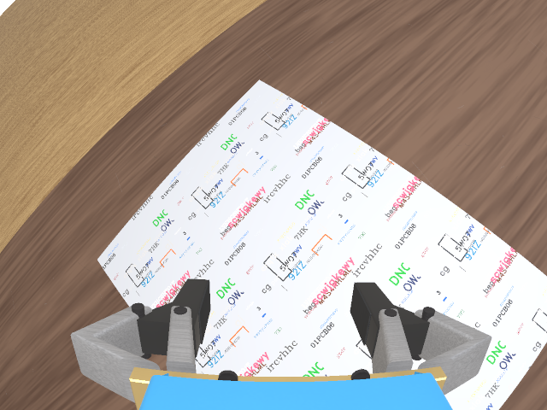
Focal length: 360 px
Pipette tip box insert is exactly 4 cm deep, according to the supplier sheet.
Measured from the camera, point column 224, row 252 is 25 cm away.
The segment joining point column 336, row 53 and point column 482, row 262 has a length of 21 cm.
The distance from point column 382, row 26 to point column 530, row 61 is 14 cm.
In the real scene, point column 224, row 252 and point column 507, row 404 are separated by 22 cm, point to point.
